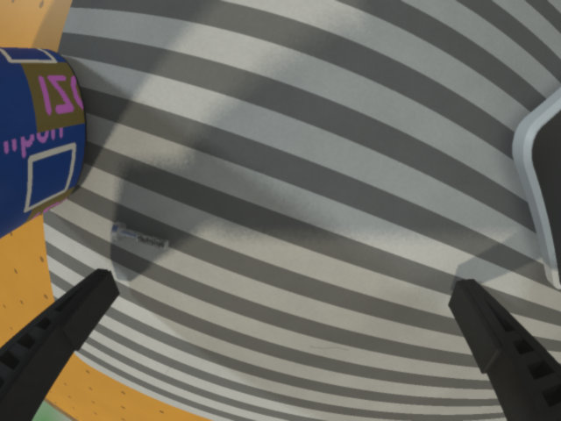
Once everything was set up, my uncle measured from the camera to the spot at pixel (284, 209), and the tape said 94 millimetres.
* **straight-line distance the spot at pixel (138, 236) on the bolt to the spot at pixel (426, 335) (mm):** 127
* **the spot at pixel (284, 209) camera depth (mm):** 94
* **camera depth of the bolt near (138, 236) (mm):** 99
